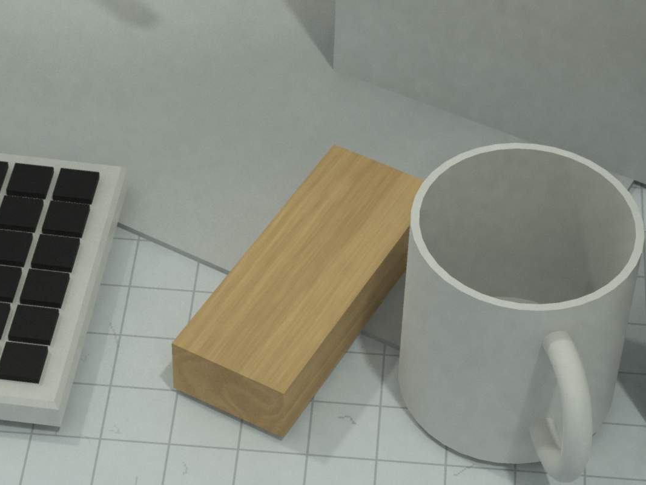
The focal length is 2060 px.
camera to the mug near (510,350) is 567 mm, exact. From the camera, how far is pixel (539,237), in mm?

623

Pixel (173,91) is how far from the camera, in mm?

711

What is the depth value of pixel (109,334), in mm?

637

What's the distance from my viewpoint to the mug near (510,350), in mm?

567

